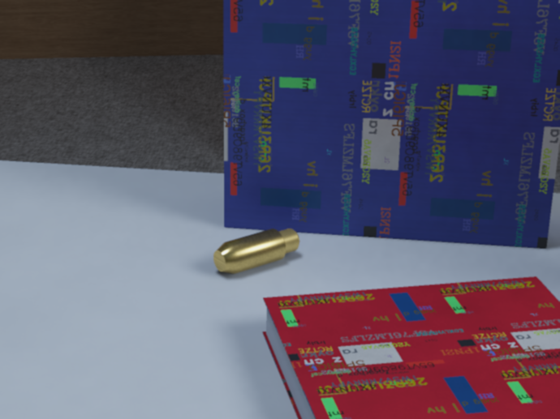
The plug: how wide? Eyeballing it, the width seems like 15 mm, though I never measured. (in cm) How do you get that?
Distance ≈ 70.2 cm
Edges: (252, 234), (261, 265)
Span in the image = √((261 − 252)² + (265 − 234)²) = 32 px
Focal length ≈ 1220 px
Physical span = distance × span in the image / focal length = 70.2 × 32 / 1220 = 1.8 cm
